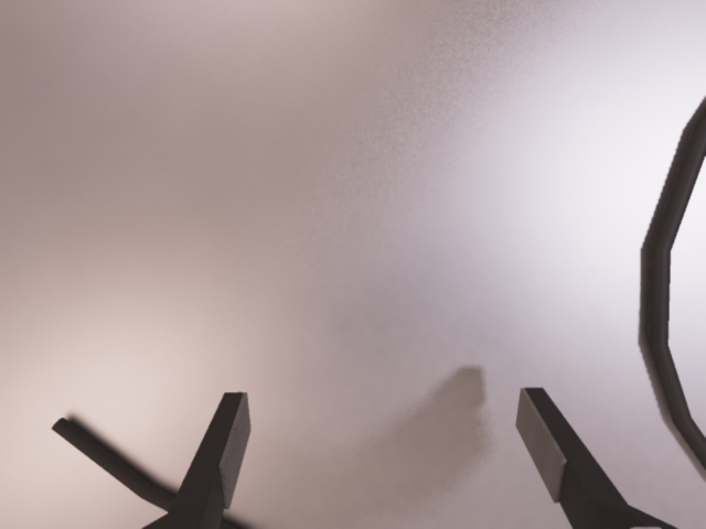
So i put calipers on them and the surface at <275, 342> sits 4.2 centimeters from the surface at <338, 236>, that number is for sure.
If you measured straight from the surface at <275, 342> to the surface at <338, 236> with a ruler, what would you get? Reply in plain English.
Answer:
Measured point to point, the surface at <275, 342> and the surface at <338, 236> are 4.2 centimeters apart.
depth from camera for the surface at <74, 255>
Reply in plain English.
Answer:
The depth of the surface at <74, 255> is 16.8 centimeters.
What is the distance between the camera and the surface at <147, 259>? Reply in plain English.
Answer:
The z-distance from the camera to the surface at <147, 259> is 16.4 centimeters.
